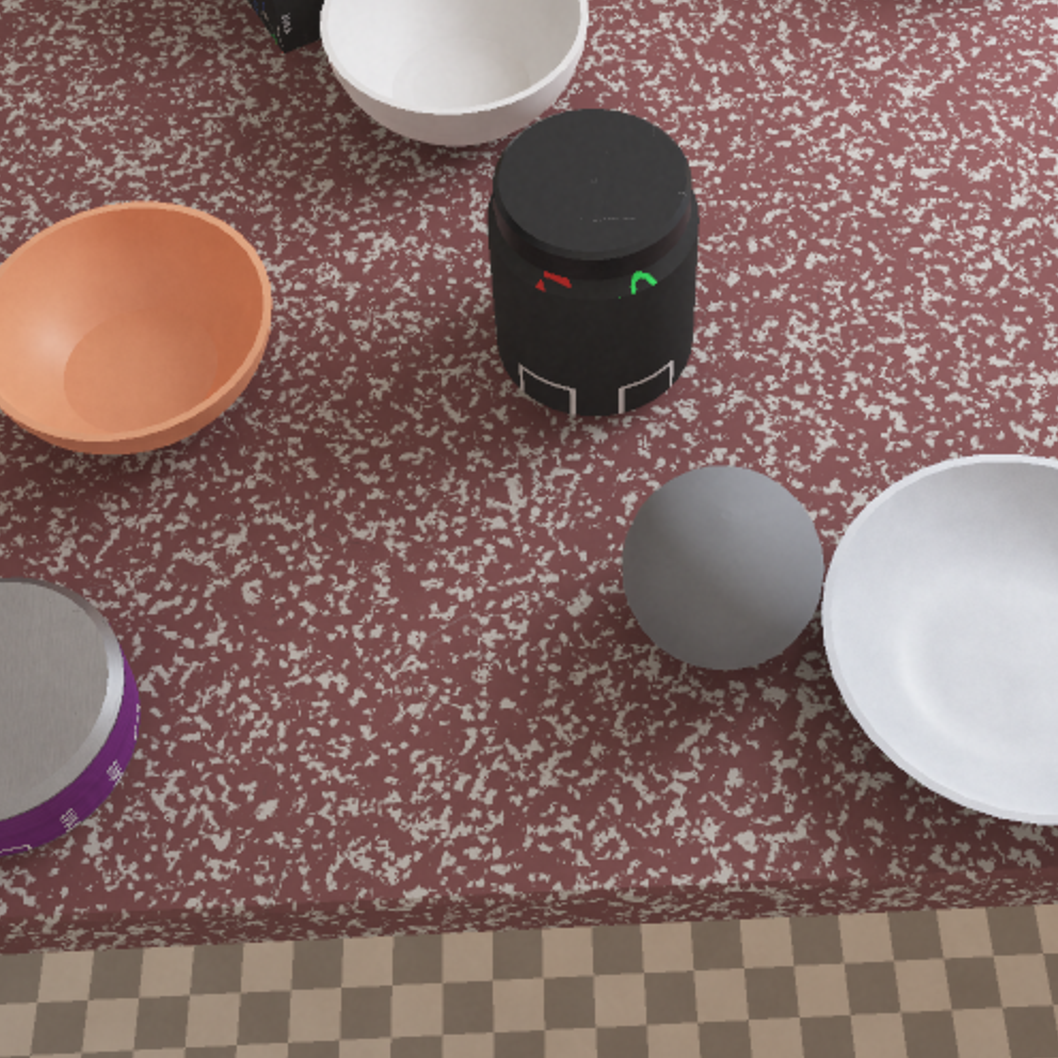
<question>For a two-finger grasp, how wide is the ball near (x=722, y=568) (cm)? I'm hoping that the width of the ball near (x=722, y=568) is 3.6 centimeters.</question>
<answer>6.4 cm</answer>
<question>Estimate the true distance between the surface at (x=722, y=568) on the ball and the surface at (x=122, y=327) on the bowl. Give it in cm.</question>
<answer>26.7 cm</answer>
